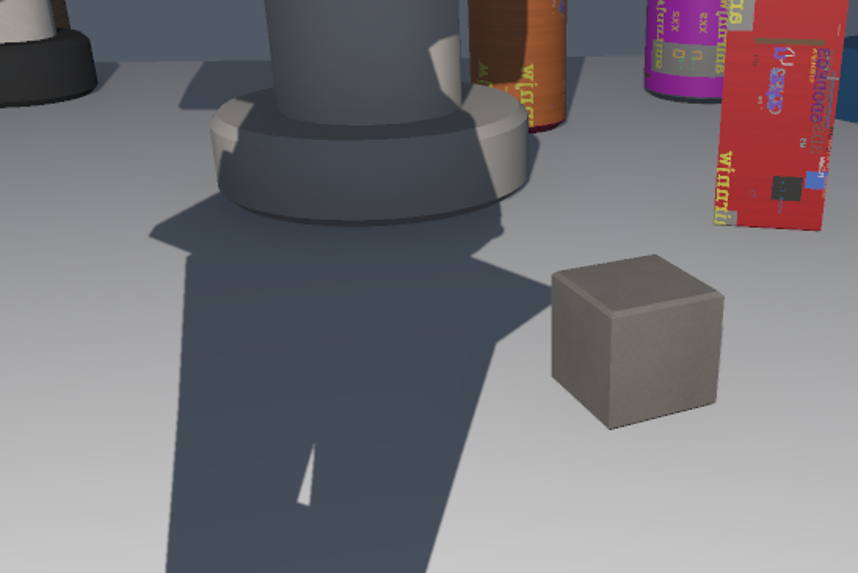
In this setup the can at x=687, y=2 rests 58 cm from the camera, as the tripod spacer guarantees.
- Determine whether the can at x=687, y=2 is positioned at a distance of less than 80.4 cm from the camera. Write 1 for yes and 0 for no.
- 1
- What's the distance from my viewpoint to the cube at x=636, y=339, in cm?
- 24.4 cm.
